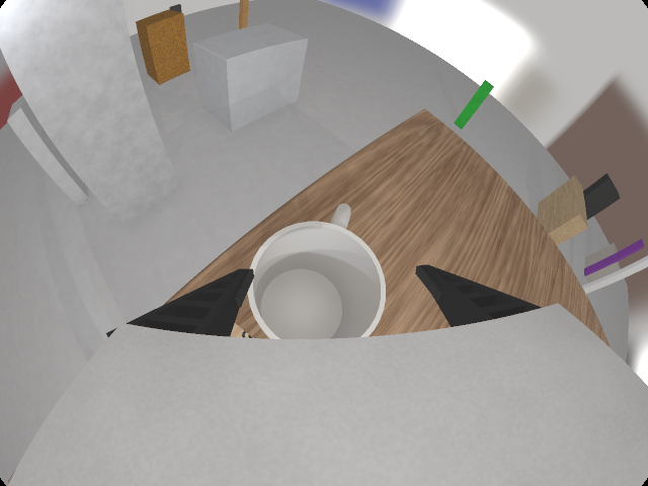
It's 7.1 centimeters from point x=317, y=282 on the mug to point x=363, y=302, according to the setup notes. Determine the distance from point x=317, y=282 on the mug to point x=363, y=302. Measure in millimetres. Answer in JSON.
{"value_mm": 71}
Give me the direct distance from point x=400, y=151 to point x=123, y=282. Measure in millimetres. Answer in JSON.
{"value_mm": 1433}
